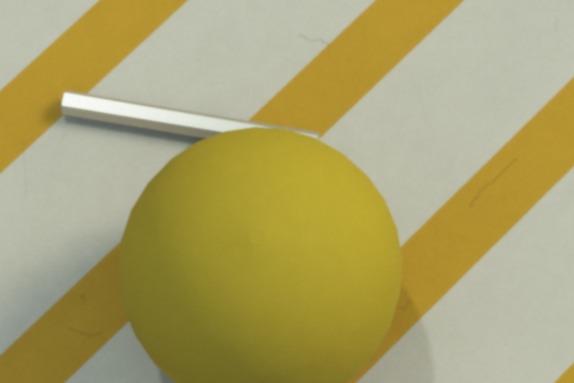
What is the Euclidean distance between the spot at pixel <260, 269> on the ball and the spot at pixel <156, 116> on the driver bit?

~5.9 cm

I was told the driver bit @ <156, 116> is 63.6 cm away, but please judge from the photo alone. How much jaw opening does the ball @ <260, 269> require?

~4.5 cm

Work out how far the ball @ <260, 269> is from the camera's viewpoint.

~28 cm

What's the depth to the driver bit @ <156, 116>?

~33 cm

